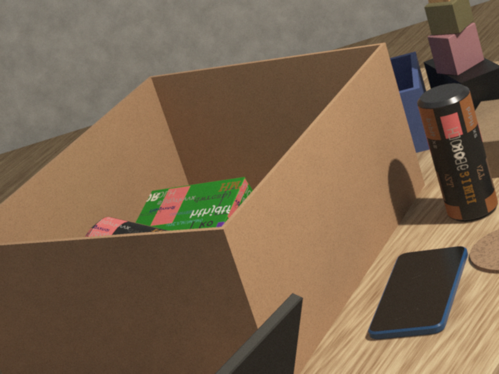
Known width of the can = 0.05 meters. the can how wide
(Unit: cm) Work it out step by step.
Actual span = 5.0 cm (as stated)
Answer: 5.0 cm
